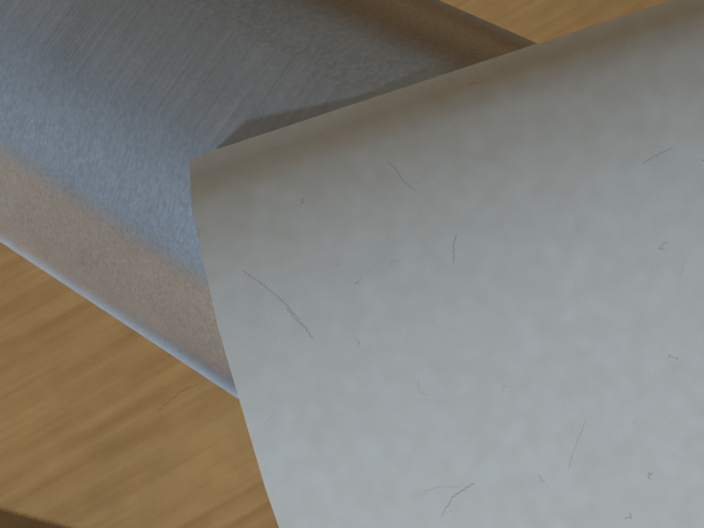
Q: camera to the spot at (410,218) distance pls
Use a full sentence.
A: Relative to the camera, the spot at (410,218) sits at a depth of 22.7 centimeters.
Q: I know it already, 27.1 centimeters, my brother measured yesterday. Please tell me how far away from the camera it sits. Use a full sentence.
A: The spot at (410,218) sits 27.1 centimeters from the camera.
